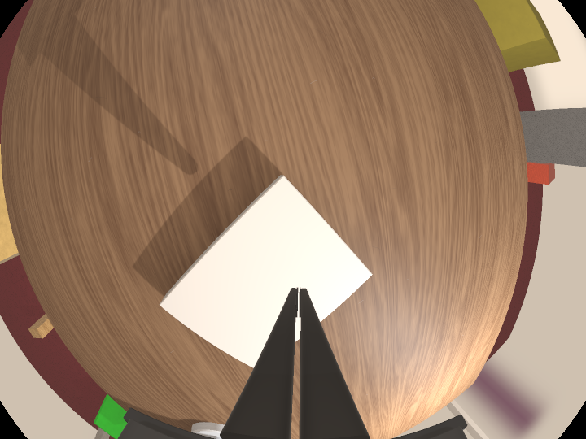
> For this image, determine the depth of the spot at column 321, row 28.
16cm
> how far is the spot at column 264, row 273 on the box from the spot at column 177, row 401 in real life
29.9cm
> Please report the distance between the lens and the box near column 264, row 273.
17.5cm
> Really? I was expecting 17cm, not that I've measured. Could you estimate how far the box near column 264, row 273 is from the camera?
17.5cm
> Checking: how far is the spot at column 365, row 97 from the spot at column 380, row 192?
9.8cm
